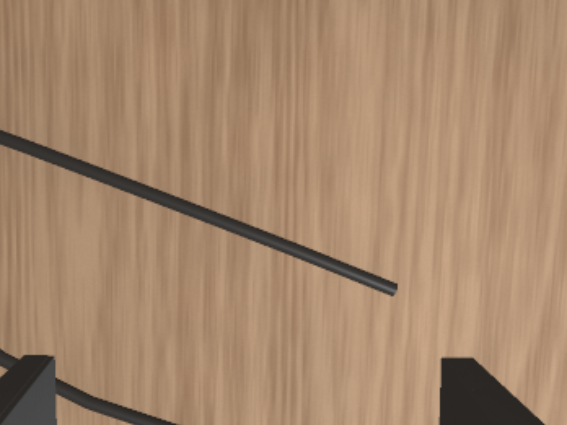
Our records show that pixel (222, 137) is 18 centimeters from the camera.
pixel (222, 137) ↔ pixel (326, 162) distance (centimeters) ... 3.4
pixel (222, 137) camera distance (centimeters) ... 18
